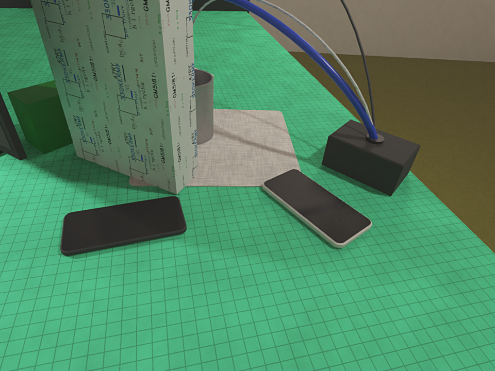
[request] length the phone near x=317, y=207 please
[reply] ~155 mm
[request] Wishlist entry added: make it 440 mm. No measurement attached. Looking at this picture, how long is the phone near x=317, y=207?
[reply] ~155 mm
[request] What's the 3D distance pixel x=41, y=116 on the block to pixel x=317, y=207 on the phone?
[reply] ~444 mm
